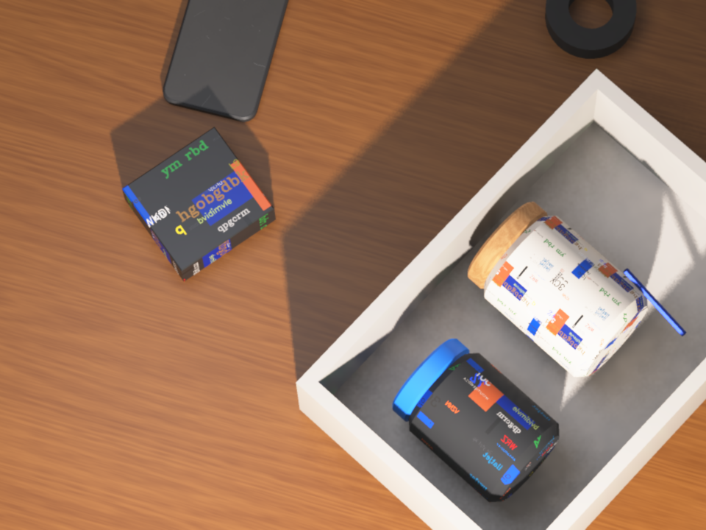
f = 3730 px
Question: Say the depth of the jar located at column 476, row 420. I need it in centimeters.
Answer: 248cm

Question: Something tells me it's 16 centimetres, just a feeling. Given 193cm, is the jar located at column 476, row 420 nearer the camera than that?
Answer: no

